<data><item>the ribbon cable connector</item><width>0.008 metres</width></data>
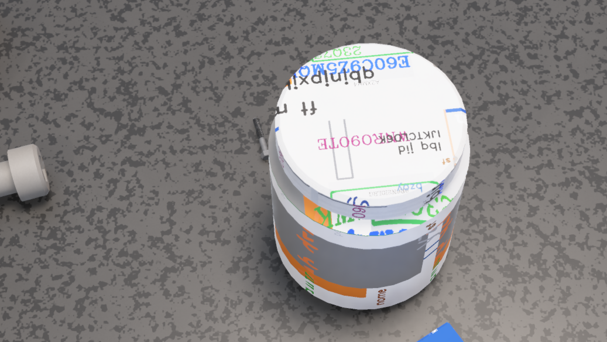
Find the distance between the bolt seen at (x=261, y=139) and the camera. 0.526 metres
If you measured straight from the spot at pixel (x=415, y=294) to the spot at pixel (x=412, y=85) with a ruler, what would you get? 0.11 metres
